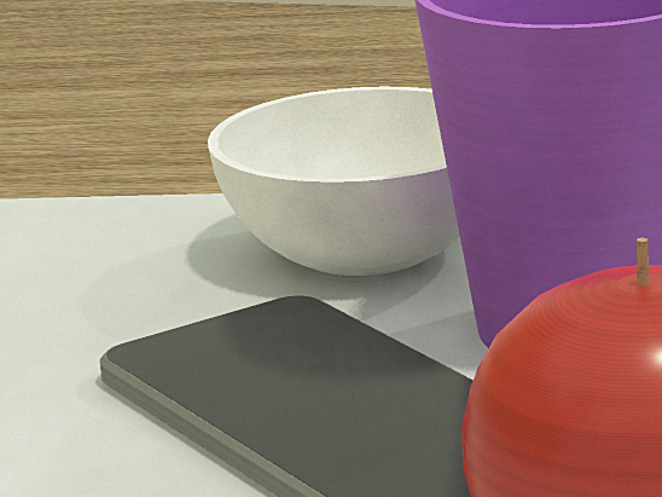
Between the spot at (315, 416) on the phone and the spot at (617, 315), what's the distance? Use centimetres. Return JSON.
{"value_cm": 14.3}

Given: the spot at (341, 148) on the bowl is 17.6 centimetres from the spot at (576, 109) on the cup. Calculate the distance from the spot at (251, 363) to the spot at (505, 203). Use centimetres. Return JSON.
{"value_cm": 8.4}

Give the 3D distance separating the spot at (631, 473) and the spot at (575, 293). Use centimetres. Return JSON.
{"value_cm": 4.9}

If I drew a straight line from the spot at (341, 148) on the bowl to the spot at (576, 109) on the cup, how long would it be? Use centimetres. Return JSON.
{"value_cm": 17.6}

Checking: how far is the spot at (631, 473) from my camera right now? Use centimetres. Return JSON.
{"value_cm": 57.5}

